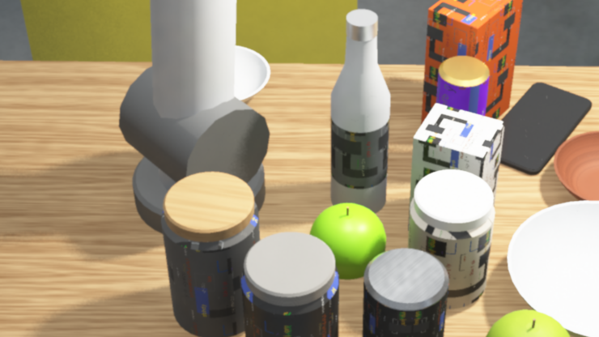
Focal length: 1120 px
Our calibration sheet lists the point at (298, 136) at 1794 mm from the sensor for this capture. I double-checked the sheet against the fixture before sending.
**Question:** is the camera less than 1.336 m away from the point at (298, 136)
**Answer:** no

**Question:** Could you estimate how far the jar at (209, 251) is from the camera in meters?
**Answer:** 1.36 m

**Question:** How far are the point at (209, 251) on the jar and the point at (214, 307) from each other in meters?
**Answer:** 0.099 m

